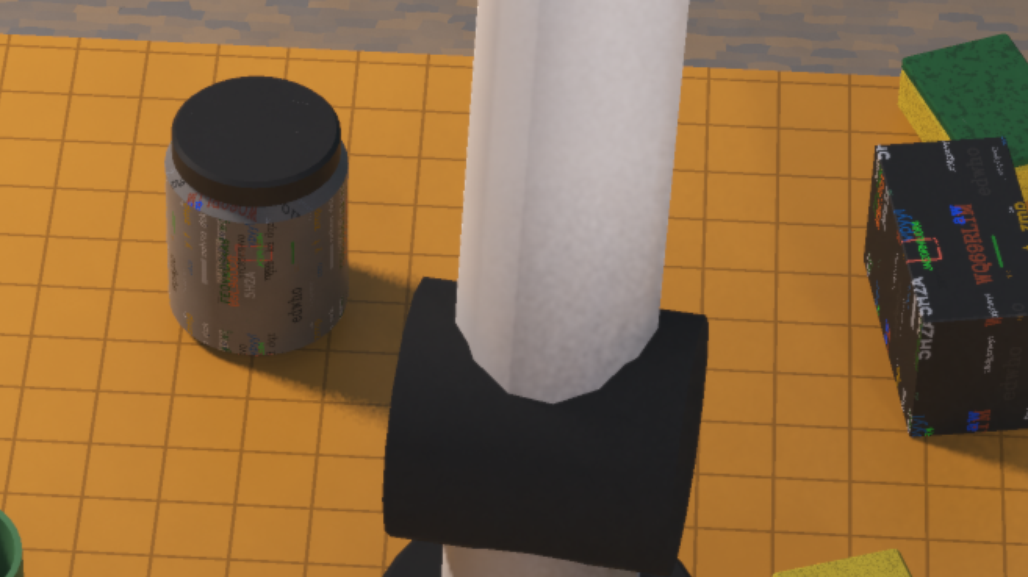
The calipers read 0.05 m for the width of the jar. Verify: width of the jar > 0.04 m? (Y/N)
Y
